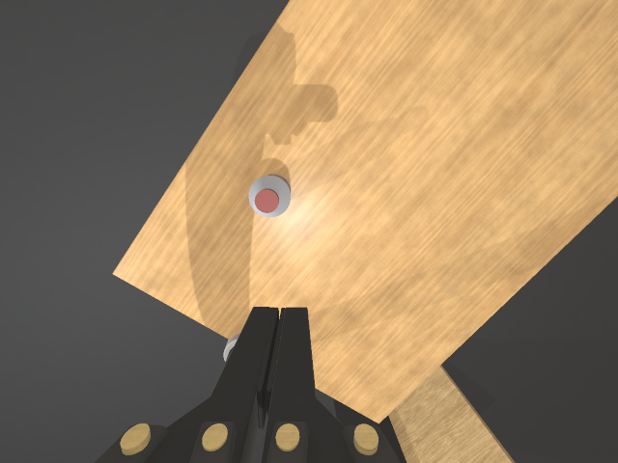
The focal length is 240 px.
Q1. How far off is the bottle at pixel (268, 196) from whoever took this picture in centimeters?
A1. 29.6

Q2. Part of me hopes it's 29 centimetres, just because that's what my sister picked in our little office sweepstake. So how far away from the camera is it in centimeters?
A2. 29.6

